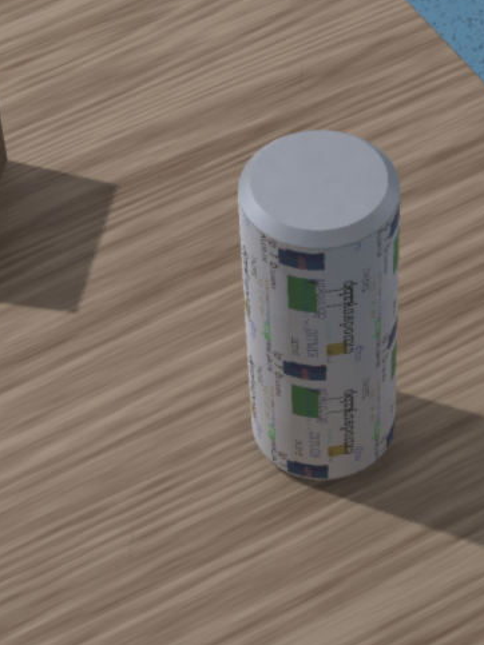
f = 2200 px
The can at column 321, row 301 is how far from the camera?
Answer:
723 millimeters
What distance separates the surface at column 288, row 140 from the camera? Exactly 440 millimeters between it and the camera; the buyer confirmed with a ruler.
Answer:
440 millimeters
